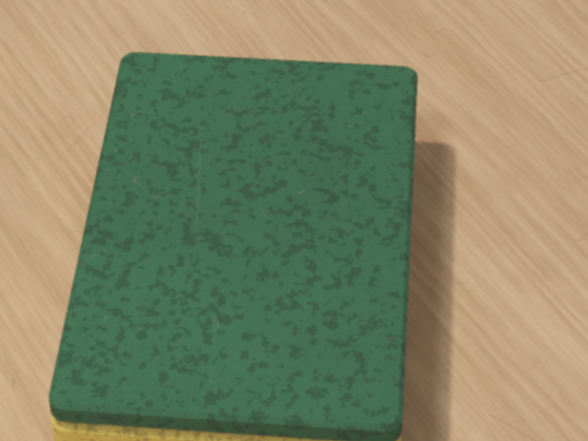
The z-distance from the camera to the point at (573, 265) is 17 inches.
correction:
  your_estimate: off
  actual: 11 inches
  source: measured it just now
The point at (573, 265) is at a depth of 11 inches.
